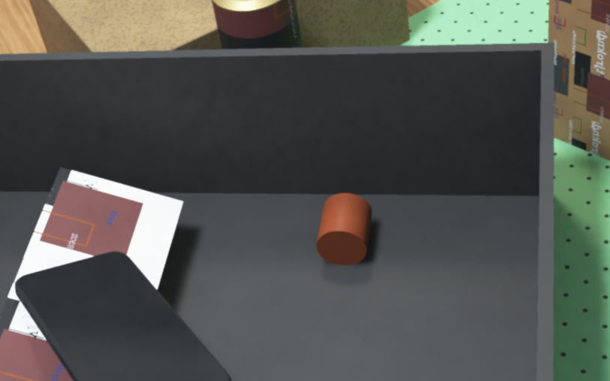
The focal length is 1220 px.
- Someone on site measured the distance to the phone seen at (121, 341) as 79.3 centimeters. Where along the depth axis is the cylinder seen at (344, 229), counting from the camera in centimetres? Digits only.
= 91.5
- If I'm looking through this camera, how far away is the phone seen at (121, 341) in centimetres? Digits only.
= 79.3
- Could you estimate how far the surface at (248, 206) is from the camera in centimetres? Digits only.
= 100.1
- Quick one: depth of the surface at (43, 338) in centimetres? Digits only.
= 83.5
